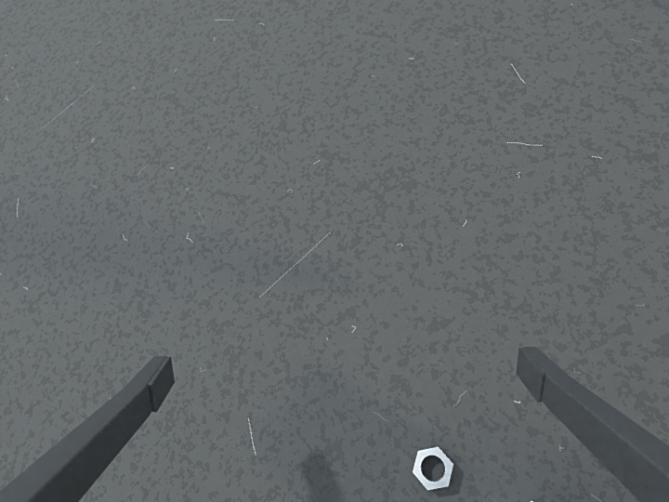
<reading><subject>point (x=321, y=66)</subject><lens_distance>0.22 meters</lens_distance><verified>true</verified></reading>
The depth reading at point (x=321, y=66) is 0.22 meters.
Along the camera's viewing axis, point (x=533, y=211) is 0.16 meters out.
